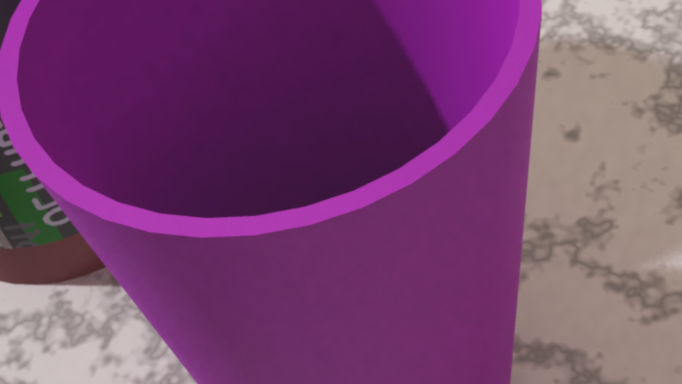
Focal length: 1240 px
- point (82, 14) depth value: 197 mm
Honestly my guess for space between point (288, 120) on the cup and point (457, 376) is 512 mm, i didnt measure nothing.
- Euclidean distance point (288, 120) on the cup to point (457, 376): 62 mm
